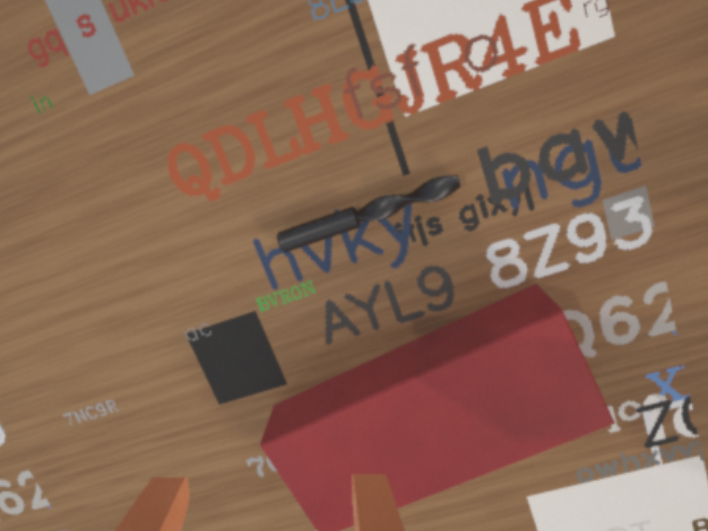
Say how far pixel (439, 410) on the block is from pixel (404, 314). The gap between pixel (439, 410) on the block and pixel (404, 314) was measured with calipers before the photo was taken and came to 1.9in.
1.9in.
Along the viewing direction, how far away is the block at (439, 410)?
8.4in.
